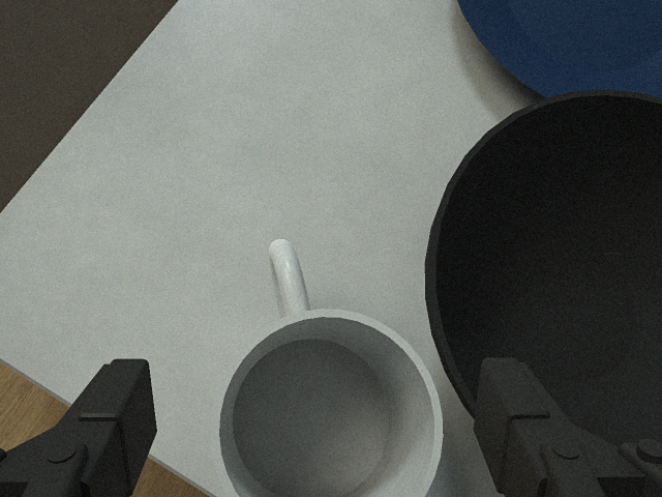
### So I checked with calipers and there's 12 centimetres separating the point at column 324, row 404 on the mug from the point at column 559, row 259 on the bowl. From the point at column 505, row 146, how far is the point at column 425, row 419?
roughly 11.3 centimetres

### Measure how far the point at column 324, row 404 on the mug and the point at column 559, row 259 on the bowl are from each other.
12 centimetres

